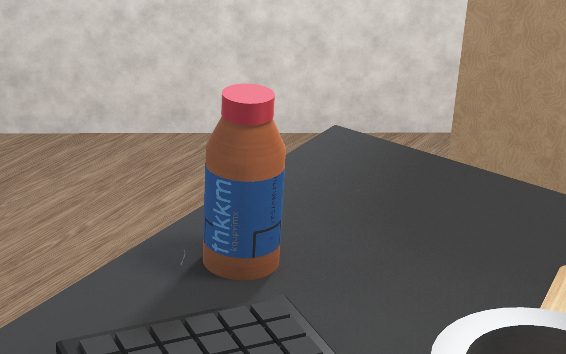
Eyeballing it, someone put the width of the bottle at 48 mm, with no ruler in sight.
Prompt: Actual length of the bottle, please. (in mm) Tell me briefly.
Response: close to 115 mm

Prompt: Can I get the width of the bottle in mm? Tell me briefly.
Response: Roughly 45 mm.

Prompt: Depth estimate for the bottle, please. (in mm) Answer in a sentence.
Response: That's 677 mm.

